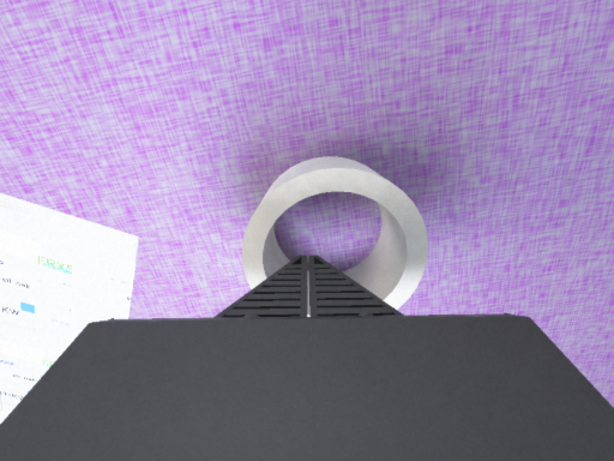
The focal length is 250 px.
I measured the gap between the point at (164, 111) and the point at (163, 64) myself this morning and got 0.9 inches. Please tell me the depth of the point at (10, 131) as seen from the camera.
5.7 inches.
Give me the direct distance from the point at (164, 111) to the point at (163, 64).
0.9 inches.
